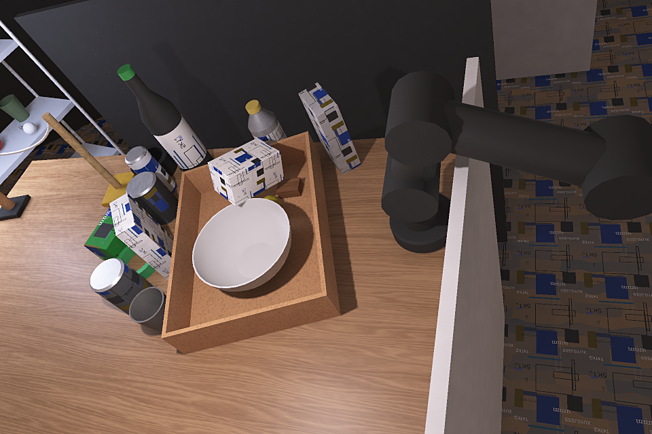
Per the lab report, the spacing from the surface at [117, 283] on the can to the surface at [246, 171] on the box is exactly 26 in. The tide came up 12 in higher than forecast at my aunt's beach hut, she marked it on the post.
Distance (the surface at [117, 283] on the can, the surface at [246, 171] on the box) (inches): 26
